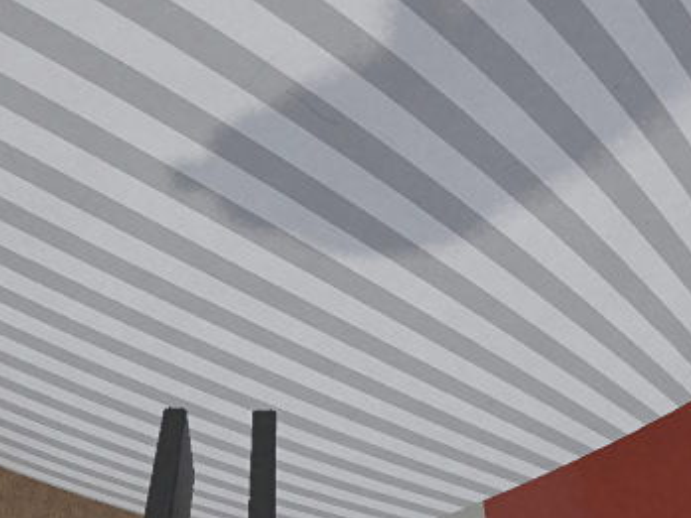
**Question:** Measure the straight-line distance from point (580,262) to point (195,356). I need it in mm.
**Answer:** 179 mm

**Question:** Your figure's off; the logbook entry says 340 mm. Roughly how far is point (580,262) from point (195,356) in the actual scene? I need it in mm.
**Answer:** 340 mm

